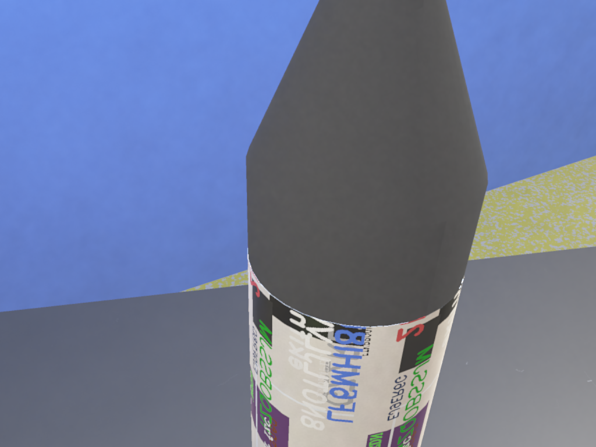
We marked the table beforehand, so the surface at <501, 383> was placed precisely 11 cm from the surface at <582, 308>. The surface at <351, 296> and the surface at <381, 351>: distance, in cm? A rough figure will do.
3 cm
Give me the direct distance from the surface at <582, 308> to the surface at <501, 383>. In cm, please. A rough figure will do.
11 cm
